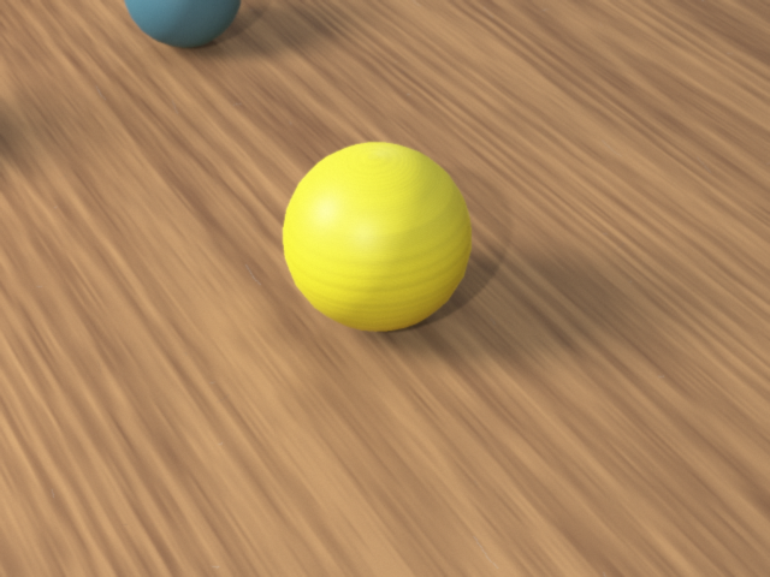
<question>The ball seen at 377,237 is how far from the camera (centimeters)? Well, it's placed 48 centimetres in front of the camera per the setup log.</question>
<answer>48</answer>
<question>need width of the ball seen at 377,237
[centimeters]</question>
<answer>6.3</answer>
